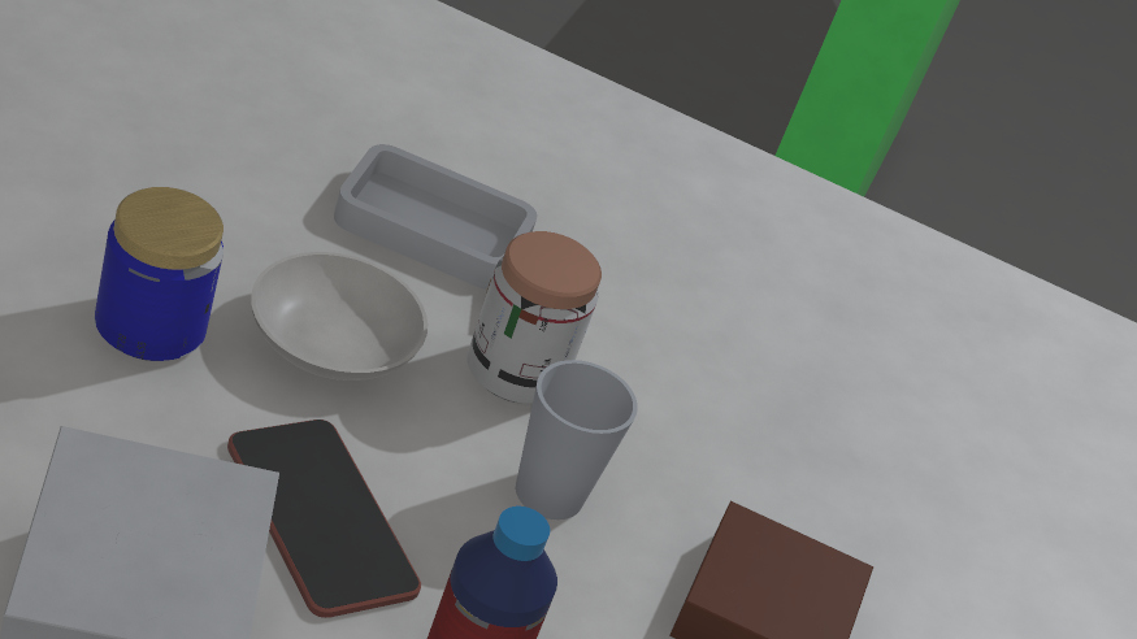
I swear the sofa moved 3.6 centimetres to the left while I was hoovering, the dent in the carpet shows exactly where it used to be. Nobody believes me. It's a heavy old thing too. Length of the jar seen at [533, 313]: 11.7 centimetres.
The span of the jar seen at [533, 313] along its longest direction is 11.7 centimetres.
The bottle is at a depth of 115.5 centimetres.
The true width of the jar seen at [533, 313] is 7.1 centimetres.
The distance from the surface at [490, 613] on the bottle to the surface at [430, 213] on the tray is 47 centimetres.
